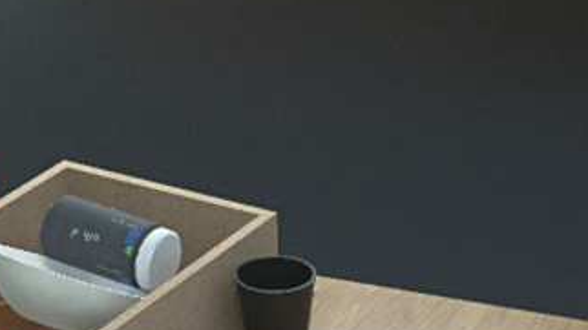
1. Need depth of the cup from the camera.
About 2.35 meters.
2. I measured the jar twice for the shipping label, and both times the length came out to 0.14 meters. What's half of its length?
0.07 meters.
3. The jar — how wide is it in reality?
About 0.06 meters.
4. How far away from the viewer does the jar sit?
About 2.34 meters.
